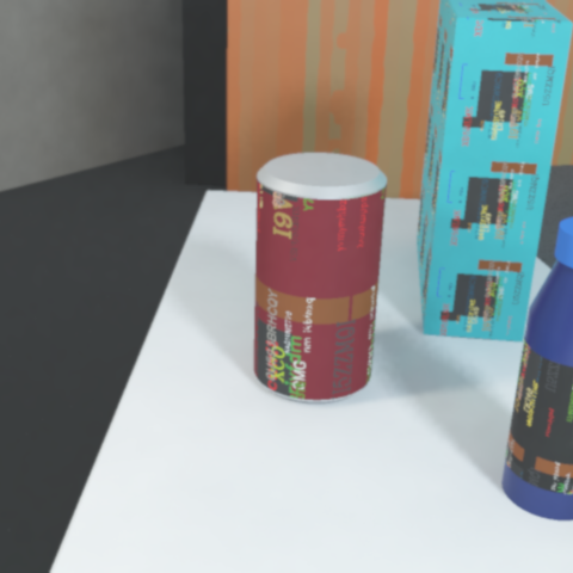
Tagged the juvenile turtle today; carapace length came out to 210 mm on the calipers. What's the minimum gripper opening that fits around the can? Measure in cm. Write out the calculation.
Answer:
Distance from the camera ~ 46.7 cm
Edges: (256, 277), (377, 280)
Size in pixels = sqrt((377 - 256)**2 + (280 - 277)**2) = 121 px
Focal length ~ 900 px
Real size = distance from the camera * size in pixels / focal length = 46.7 * 121 / 900 = 6.3 cm
